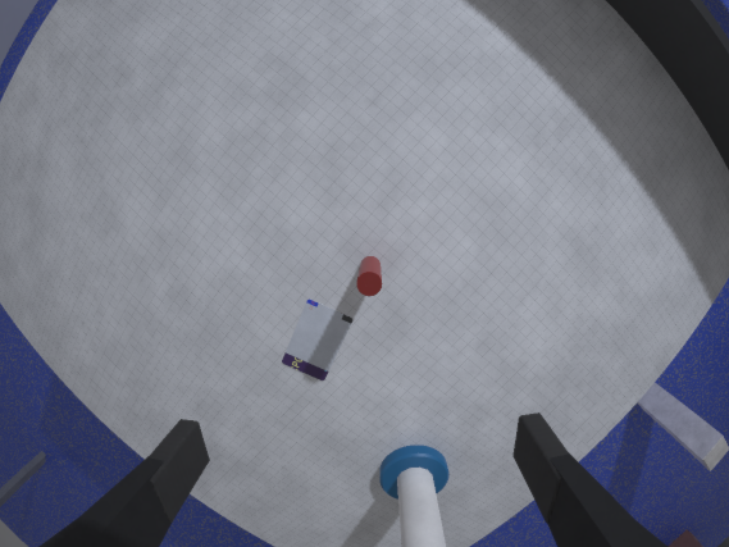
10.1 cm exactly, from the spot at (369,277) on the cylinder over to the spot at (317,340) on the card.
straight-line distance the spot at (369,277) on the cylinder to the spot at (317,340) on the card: 10.1 cm
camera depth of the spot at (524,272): 29.4 cm
